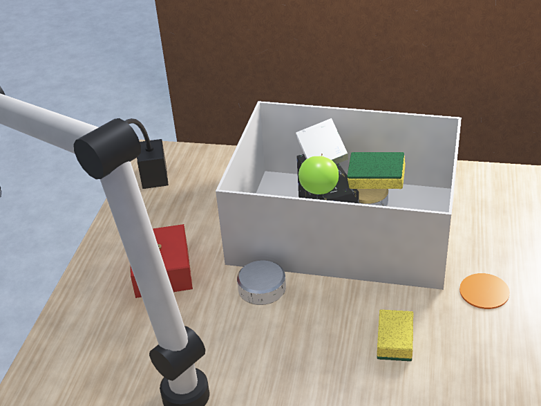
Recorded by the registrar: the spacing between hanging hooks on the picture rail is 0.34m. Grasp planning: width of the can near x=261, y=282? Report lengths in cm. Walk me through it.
Distance from the camera ≈ 140.8 cm
Opposite edges: (237, 282), (285, 282)
Span in pixels = 285 - 237 = 48 px
Focal length ≈ 810 px
True span = distance from the camera · span in pixels / focal length = 140.8 · 48 / 810 = 8.3 cm
